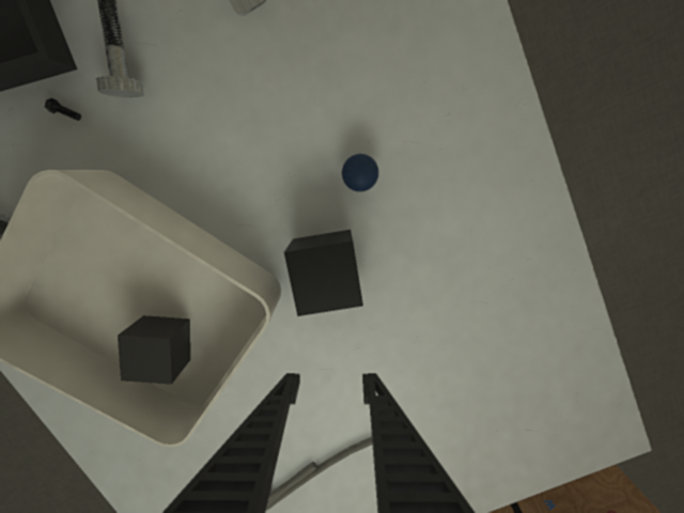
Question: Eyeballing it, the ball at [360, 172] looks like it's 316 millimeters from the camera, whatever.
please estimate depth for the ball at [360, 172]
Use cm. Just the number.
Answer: 25.4

